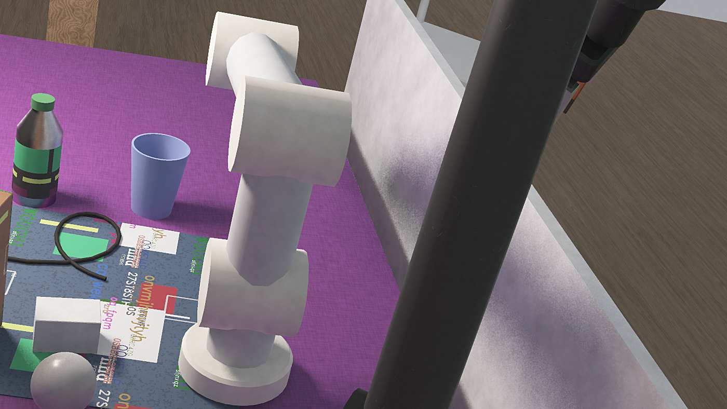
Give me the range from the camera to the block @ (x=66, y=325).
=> approx. 1120 mm
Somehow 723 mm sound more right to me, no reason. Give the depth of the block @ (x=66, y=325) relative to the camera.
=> approx. 1120 mm
